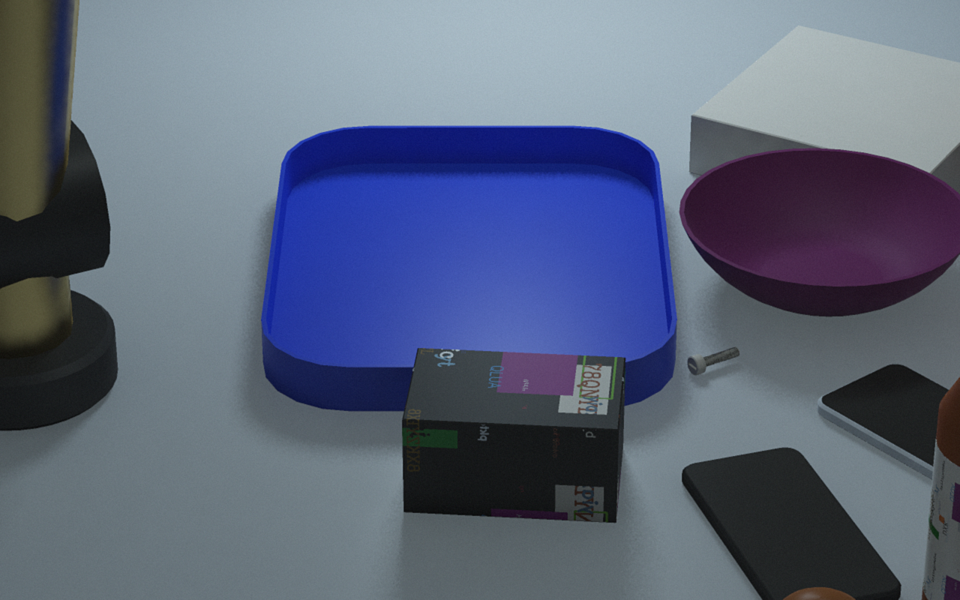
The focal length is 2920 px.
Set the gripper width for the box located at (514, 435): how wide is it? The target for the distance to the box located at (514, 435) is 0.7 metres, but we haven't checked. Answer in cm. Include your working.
Distance: about 152.5 cm
Opposite edges: (402, 430), (622, 440)
Apparent span = sqrt((622 - 402)^2 + (440 - 430)^2) = 220 px
Actual span = distance * apparent span / focal length = 152.5 * 220 / 2920 = 11.5 cm
